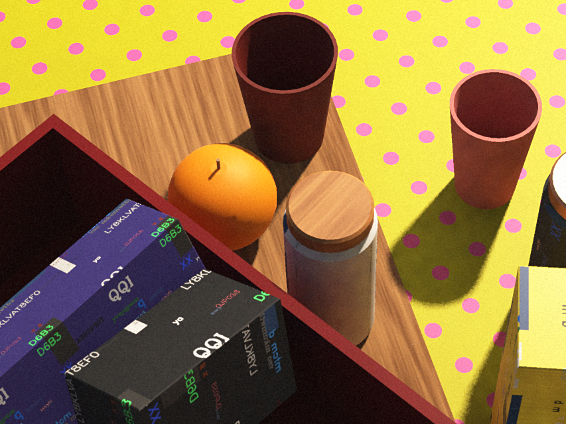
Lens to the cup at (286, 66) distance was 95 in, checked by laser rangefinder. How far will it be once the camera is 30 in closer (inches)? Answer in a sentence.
Going by the figure you gave, it's 65 in.

